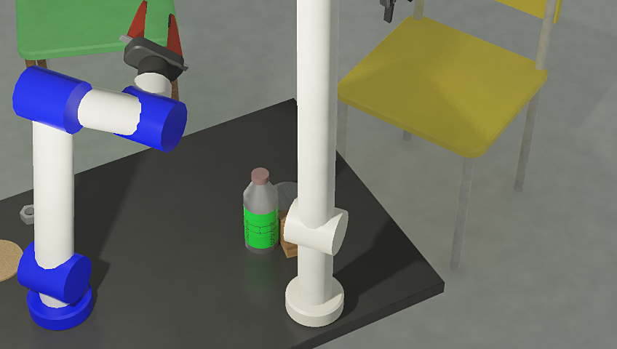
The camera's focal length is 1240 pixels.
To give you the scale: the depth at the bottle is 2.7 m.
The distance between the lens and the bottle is 2.7 m.
